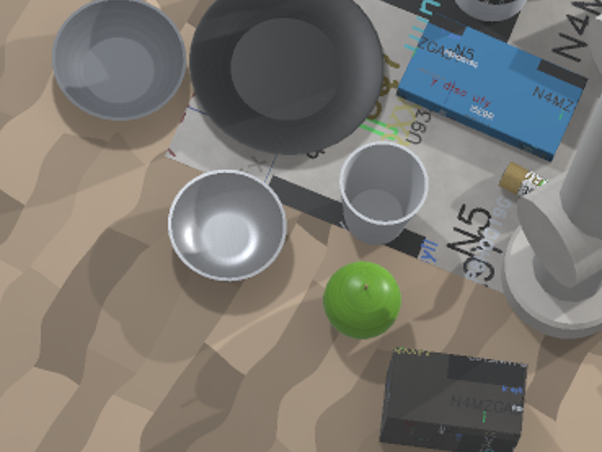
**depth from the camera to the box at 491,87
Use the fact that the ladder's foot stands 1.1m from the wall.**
The distance between the lens and the box at 491,87 is 3.3m.

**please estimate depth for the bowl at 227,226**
The distance between the lens and the bowl at 227,226 is 3.25m.

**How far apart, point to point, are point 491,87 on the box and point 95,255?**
The segment joining point 491,87 on the box and point 95,255 has a length of 0.4m.

